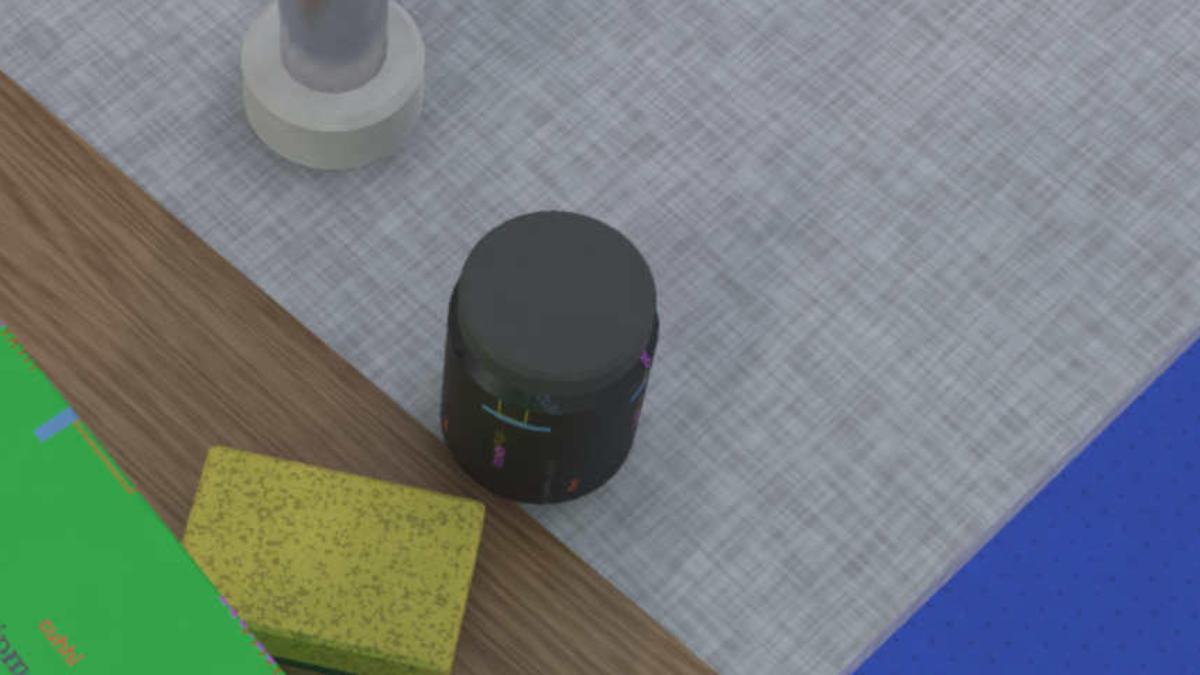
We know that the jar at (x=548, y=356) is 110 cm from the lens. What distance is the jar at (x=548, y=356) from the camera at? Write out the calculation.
Depth = 110.0 cm (your figure)
Answer: 110.0 cm
